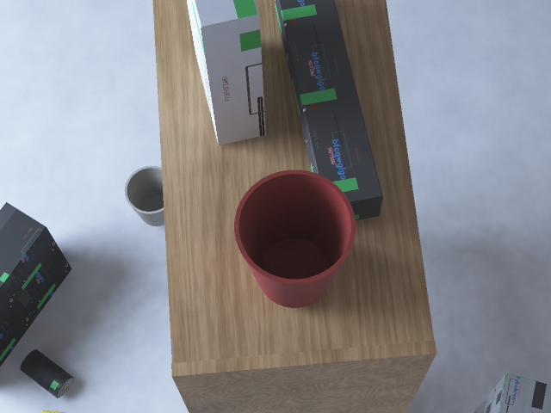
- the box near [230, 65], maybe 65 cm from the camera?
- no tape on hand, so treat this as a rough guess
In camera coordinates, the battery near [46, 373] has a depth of 138.6 cm.
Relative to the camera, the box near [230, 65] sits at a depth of 72.4 cm.
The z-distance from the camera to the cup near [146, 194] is 149.3 cm.
